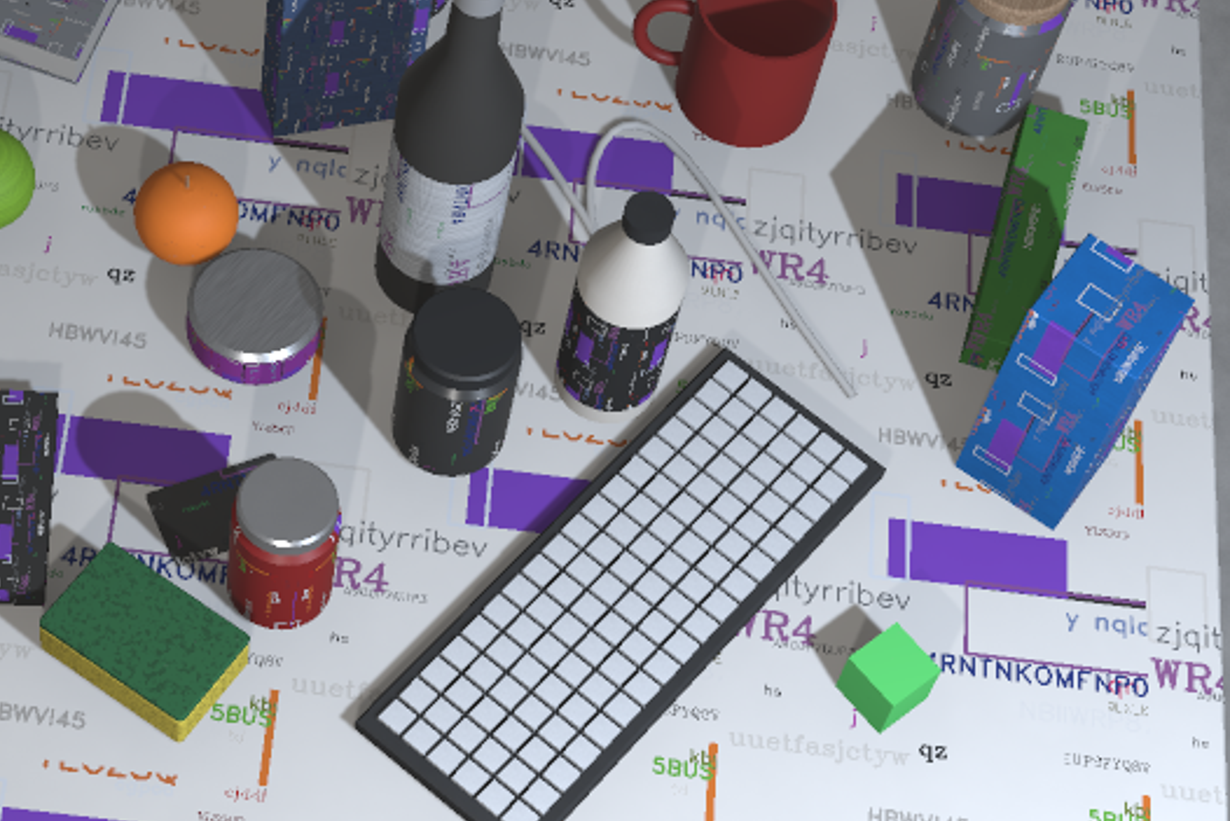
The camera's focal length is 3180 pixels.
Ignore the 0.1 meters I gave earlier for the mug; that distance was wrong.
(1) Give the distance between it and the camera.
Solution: approx. 2.14 meters
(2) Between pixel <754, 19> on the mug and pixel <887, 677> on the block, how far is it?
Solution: approx. 0.5 meters
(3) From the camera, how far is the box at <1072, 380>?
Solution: approx. 1.87 meters
